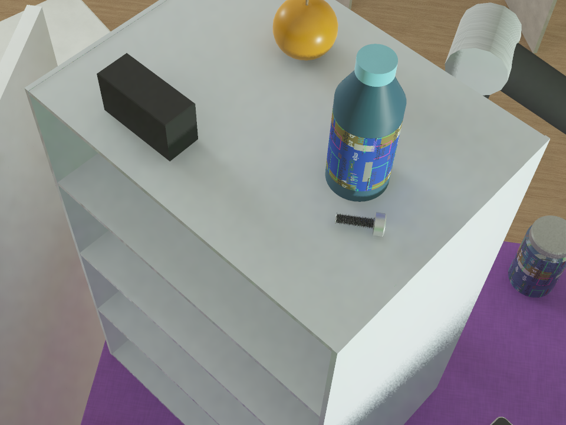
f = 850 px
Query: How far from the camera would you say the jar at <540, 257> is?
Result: Approx. 121.7 cm
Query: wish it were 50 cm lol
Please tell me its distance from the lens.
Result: Approx. 121.7 cm
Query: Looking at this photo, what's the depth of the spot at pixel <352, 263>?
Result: Approx. 67.6 cm
